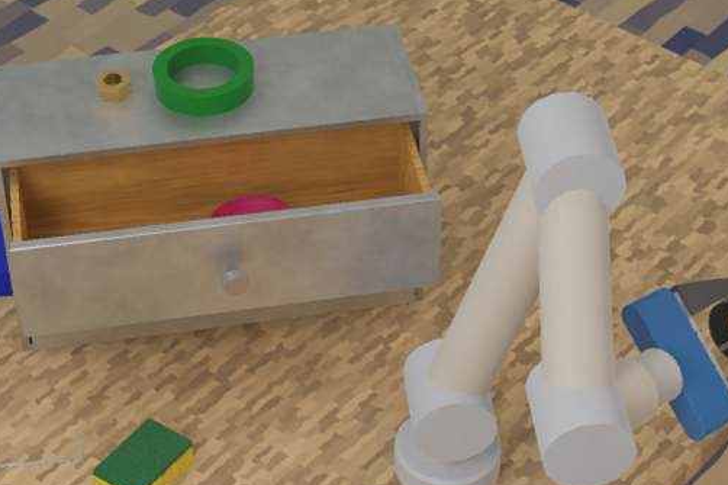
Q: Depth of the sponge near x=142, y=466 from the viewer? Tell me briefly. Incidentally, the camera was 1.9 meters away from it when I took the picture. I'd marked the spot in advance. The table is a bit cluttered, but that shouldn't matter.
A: 1.9 meters, as you mentioned.
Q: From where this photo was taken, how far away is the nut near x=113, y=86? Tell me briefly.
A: Depth: 1.96 meters.
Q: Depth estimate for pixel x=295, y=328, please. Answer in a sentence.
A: The camera is 2.1 meters from pixel x=295, y=328.
